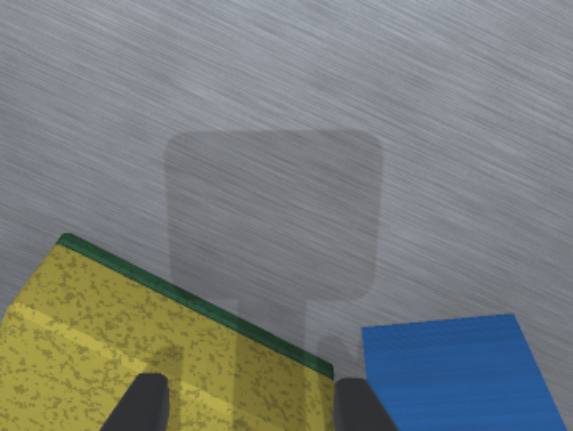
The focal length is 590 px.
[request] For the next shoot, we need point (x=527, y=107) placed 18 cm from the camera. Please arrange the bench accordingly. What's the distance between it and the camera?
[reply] Close to 15.1 cm.
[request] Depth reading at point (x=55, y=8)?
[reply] Maybe 14.3 cm.
